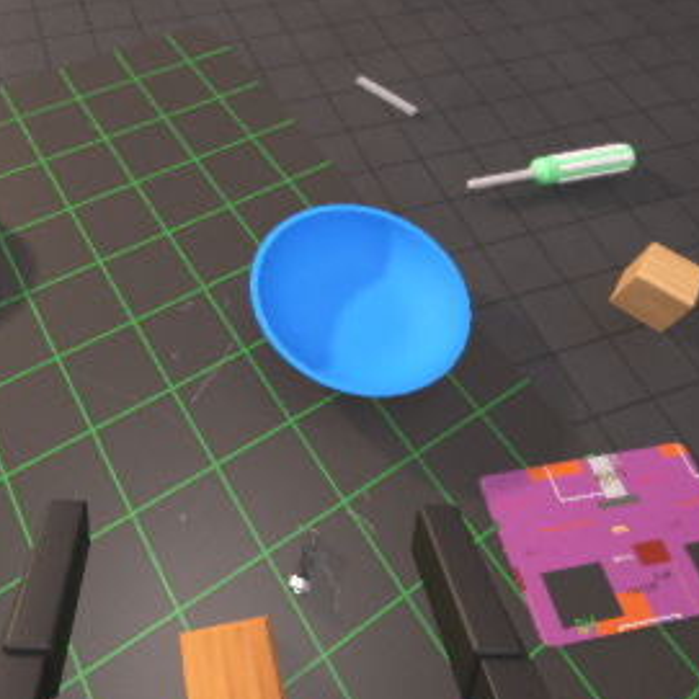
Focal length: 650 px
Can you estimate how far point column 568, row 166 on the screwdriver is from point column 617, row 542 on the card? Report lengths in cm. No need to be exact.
17 cm
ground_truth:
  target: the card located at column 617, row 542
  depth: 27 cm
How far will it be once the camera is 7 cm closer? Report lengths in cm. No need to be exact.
20 cm
